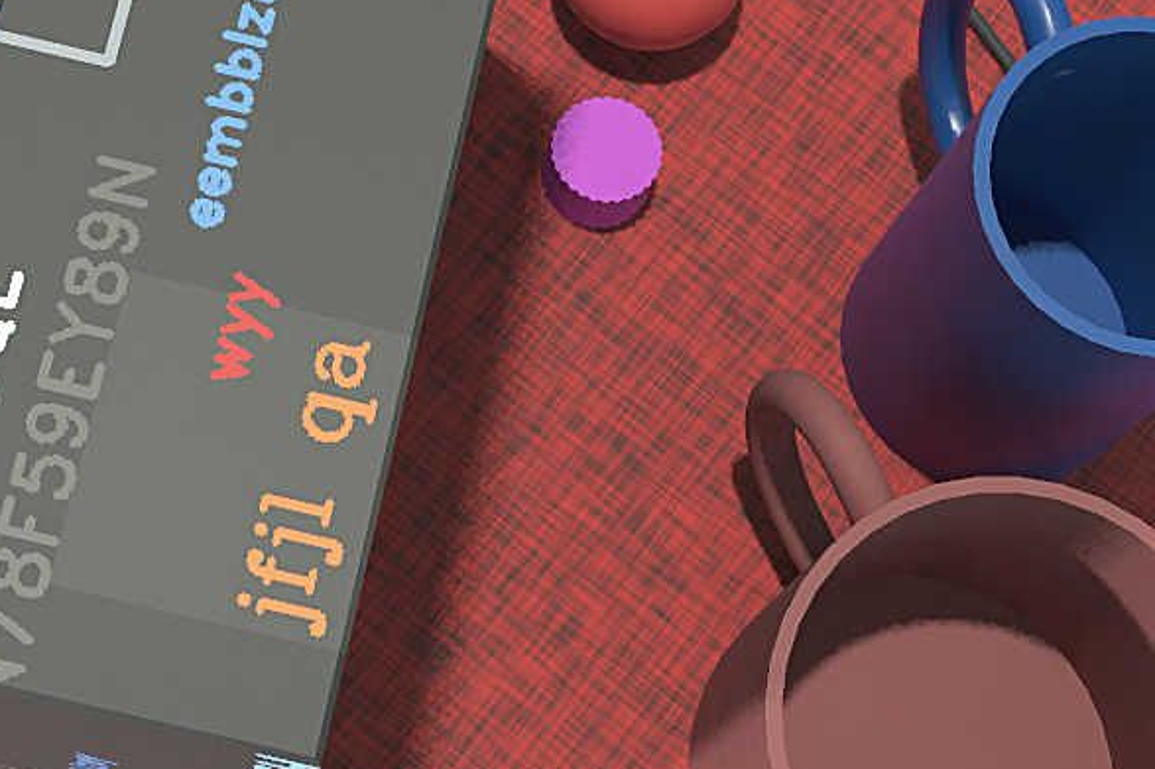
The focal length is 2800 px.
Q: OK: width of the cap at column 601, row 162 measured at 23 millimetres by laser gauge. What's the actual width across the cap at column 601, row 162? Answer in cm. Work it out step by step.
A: Physical size ~ 2.3 cm, as given
No estimate is needed, so the answer is 2.3 cm.
